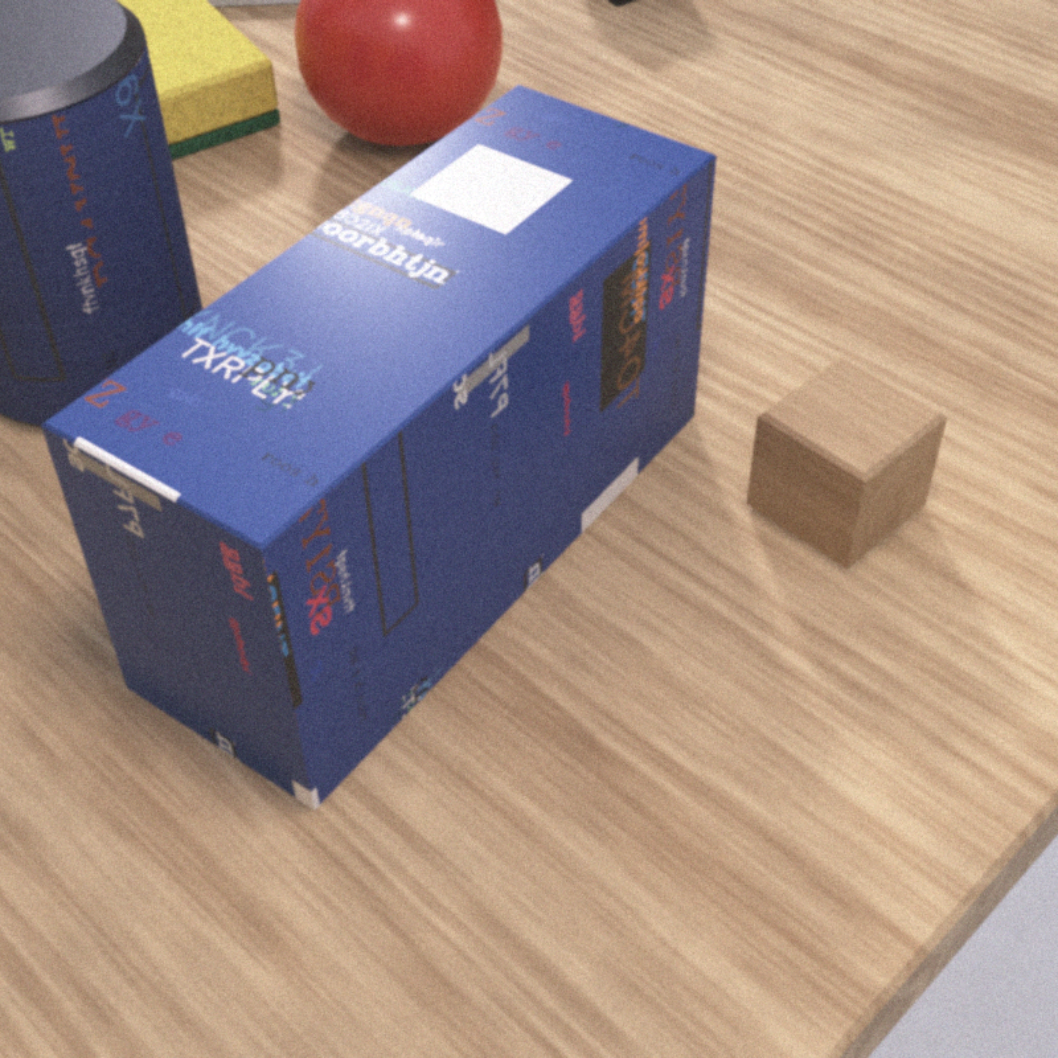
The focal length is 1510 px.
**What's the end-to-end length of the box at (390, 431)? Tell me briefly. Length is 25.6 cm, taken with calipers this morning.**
It's 25.6 cm long.

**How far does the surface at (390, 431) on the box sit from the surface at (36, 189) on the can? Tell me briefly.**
18.8 cm

